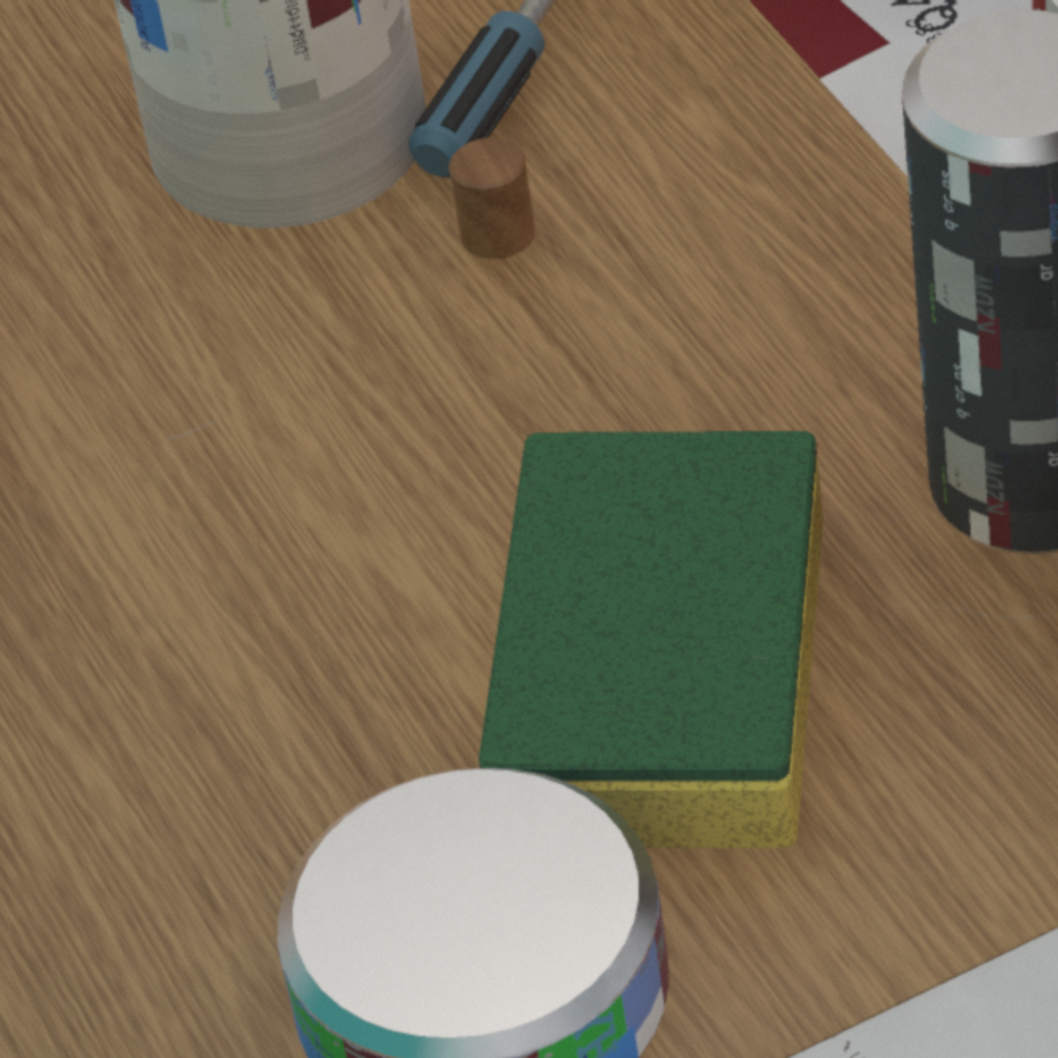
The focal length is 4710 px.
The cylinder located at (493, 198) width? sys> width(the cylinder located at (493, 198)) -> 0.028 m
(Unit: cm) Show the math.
Real span = 2.8 cm (from the question)
So the width is 2.8 cm.
